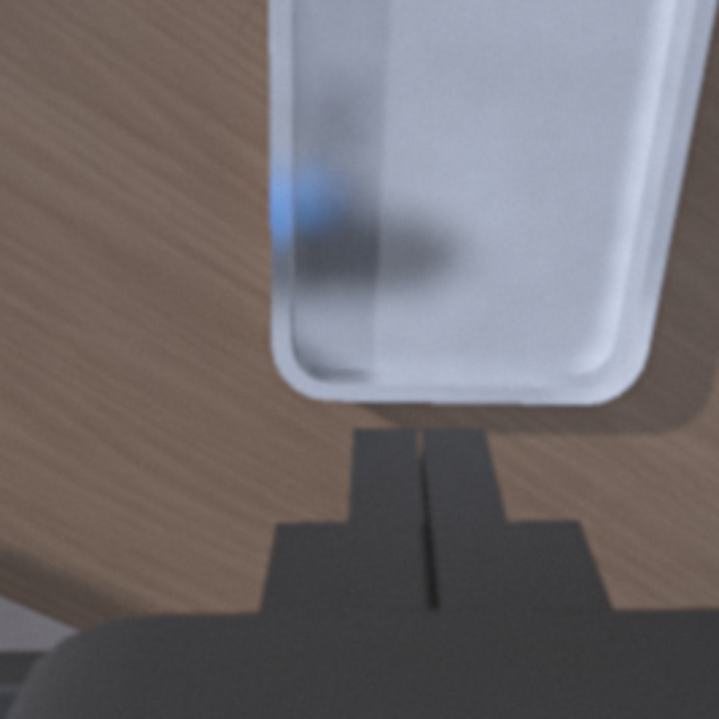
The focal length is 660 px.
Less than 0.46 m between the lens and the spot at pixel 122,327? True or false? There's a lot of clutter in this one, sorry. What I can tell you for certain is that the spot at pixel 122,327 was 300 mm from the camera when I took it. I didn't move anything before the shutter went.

True

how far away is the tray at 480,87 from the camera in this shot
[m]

0.264 m

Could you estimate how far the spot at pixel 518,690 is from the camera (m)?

0.09 m

